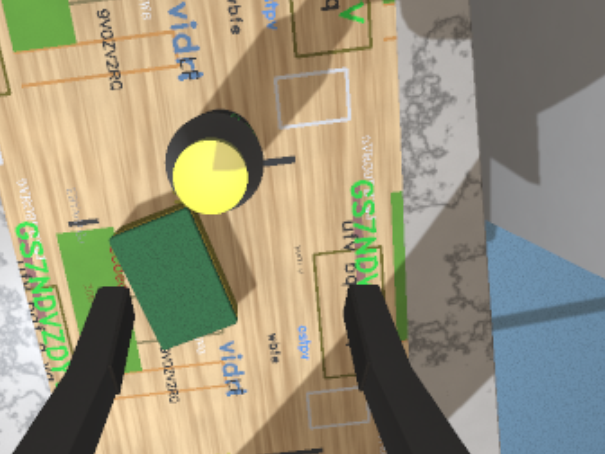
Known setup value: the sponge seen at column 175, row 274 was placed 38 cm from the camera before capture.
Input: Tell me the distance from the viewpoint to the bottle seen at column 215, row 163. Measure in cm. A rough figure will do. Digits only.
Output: 24
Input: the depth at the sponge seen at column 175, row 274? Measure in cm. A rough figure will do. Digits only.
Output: 38
